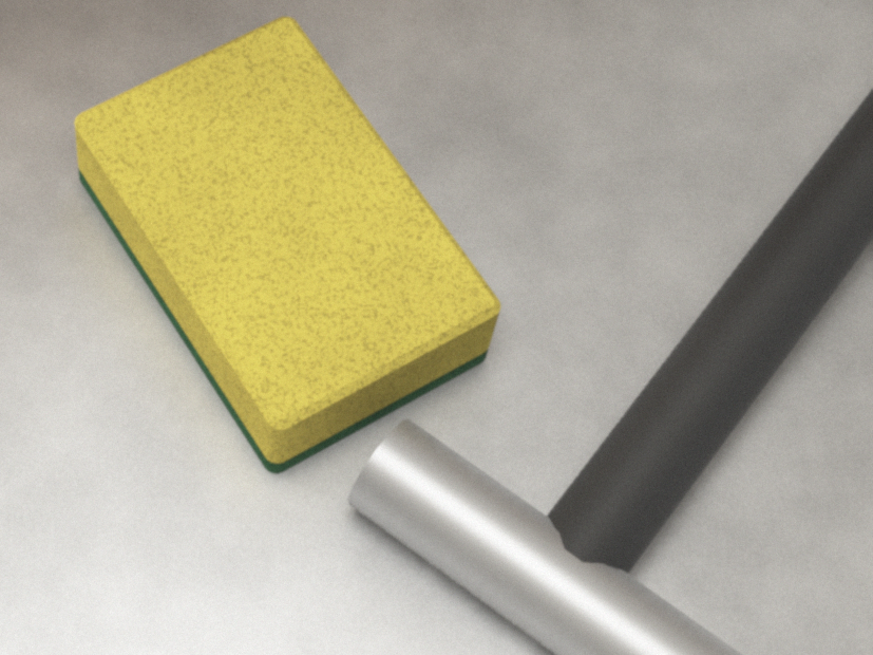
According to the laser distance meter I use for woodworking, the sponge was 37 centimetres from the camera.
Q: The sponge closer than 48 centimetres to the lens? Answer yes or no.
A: Yes.
